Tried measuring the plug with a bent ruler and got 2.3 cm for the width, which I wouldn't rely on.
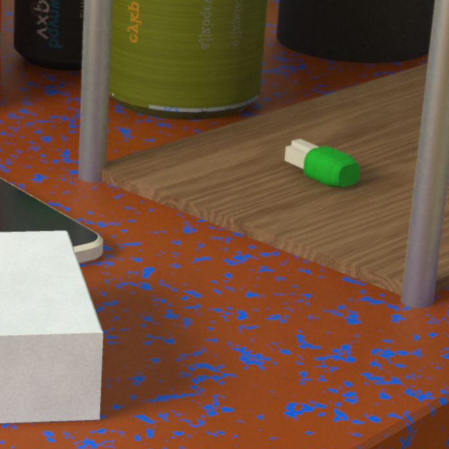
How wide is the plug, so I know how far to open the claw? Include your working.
Depth: about 78.2 cm
Edges: (314, 180), (328, 146)
Span in the image = sqrt((328 - 314)^2 + (180 - 146)^2) = 37 px
Focal length: about 1790 px
Real span = depth * span in the image / focal length = 78.2 * 37 / 1790 = 1.6 cm
